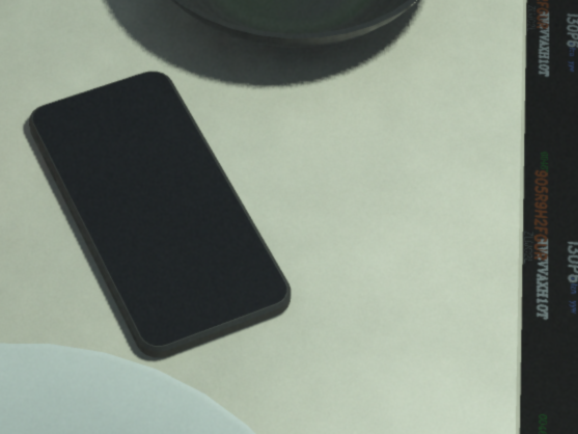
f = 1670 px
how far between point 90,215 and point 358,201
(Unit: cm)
12.4
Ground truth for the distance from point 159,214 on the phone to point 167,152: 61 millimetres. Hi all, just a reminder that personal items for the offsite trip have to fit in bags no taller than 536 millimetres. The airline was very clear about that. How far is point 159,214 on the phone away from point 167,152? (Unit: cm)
6.1
